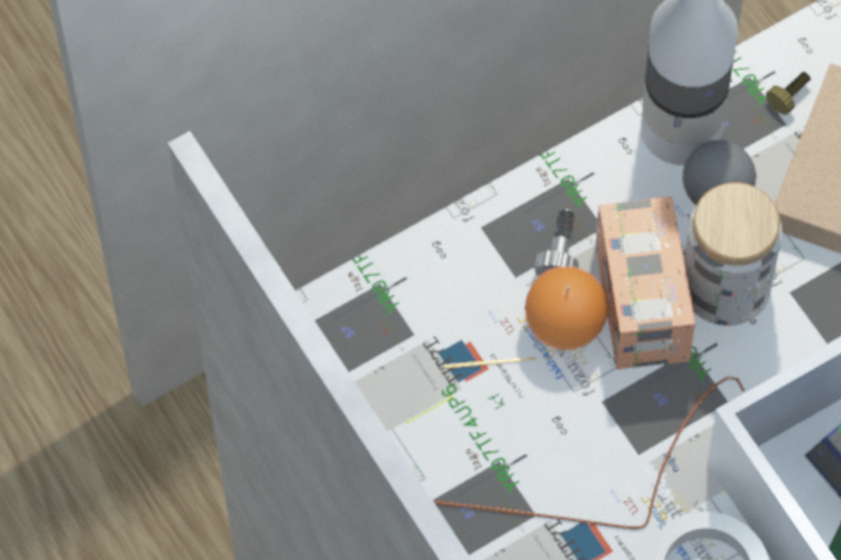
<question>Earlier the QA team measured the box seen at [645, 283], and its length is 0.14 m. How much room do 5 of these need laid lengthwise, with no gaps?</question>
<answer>That comes to 0.7 m.</answer>
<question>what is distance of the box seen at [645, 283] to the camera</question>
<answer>The camera is 2.77 m from the box seen at [645, 283].</answer>
